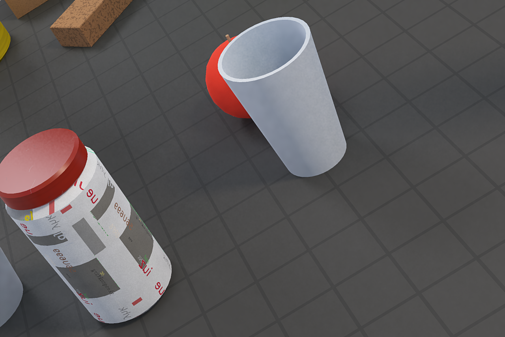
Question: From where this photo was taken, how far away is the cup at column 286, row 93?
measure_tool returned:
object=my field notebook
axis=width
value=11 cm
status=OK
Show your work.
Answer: Real size ≈ 5.9 cm
Endpoints: (247, 112), (328, 86)
Size in pixels = √((328 − 247)² + (112 − 86)²) = 85 px
Focal length ≈ 940 px
Depth = focal length × real size ÷ size in pixels = 940 × 5.9 ÷ 85 = 65.2 cm
